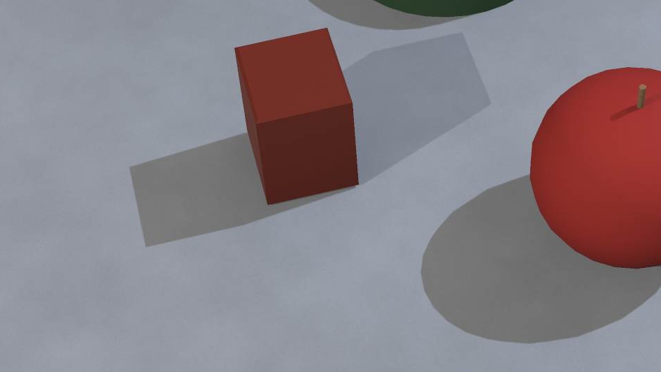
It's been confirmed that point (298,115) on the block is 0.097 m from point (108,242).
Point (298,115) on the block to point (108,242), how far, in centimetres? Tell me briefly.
Based on your figure, 9.7 centimeters.
